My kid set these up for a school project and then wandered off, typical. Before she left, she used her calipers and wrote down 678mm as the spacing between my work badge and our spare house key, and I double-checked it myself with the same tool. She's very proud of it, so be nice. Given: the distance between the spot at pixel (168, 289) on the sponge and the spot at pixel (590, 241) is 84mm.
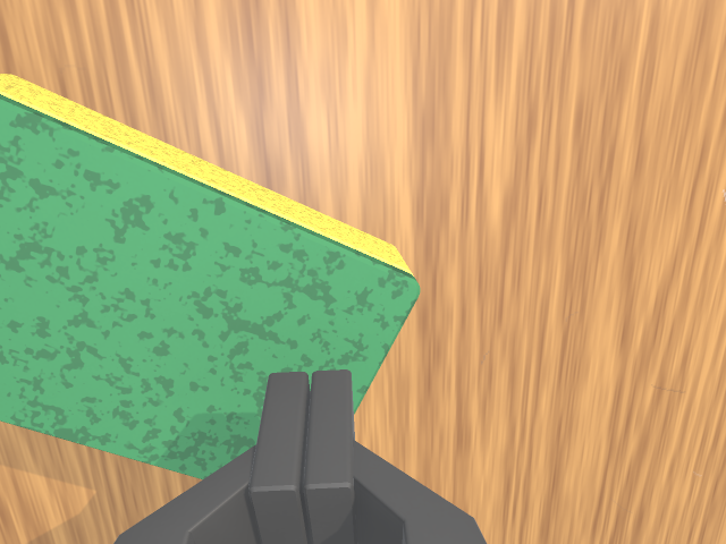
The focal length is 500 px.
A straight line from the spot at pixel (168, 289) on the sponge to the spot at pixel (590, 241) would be 84mm long.
